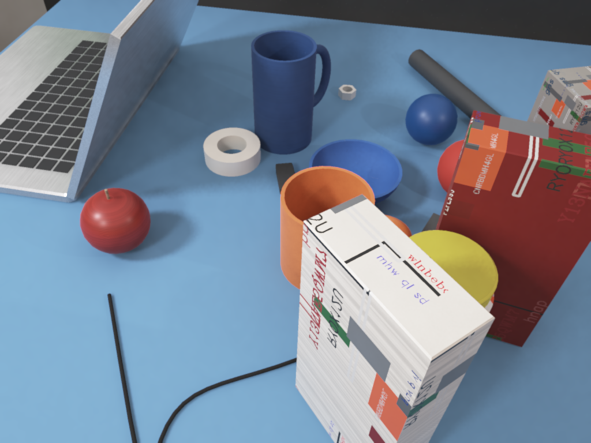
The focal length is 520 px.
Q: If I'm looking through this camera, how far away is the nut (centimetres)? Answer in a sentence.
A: That's 65.4 centimetres.
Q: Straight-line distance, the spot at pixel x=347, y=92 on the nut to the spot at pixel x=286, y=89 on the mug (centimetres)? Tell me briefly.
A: Looks like 15.4 centimetres.
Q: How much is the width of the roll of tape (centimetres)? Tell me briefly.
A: About 5.8 centimetres across.
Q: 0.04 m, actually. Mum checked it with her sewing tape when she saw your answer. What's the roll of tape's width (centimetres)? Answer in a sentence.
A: The stated value is 4 centimetres.
